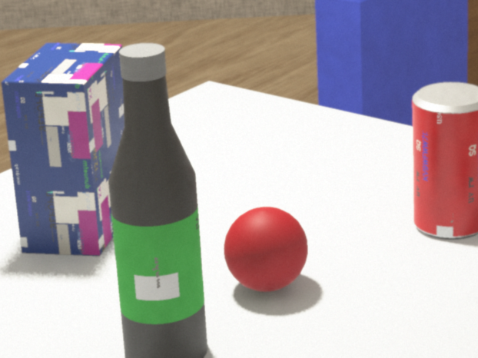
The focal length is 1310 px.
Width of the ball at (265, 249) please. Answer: The width across the ball at (265, 249) works out to 65 millimeters.
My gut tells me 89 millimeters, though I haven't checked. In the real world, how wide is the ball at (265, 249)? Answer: The ball at (265, 249) has a width of 65 millimeters.
